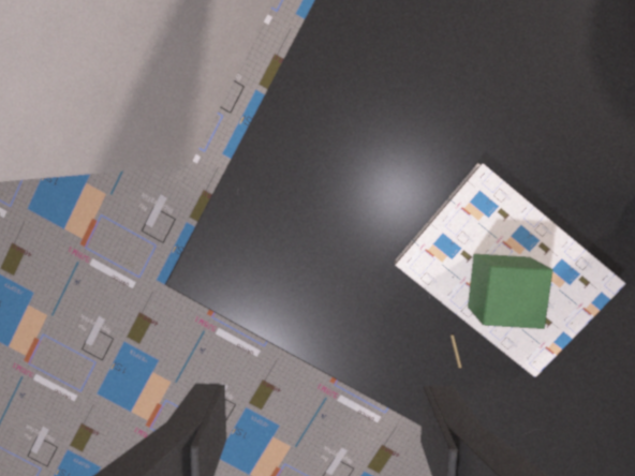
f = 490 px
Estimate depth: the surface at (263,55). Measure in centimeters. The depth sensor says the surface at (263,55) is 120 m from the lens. It looks closer to 120 cm, so I'd double-check that 120 m.
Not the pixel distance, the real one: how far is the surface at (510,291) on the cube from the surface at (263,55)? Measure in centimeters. 97.1 cm
